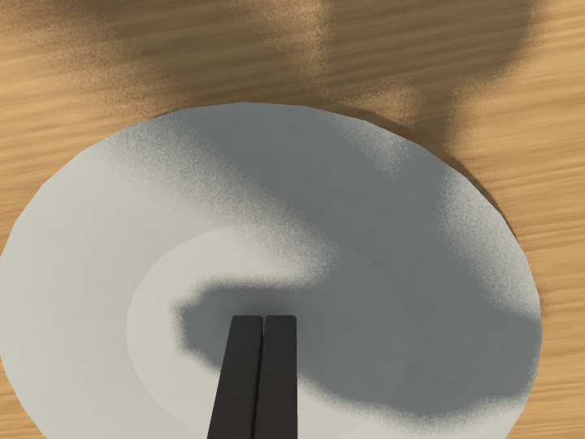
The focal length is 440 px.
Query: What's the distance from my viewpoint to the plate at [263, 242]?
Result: Looks like 13.8 cm.
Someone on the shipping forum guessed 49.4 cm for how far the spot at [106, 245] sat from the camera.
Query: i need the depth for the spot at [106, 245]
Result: Estimated at 13.3 cm.
